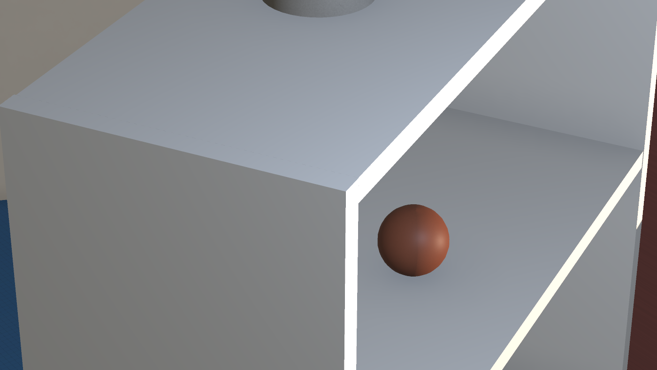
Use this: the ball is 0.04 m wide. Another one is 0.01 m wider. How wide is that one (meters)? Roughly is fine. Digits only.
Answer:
0.05
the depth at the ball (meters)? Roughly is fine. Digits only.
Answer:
1.06
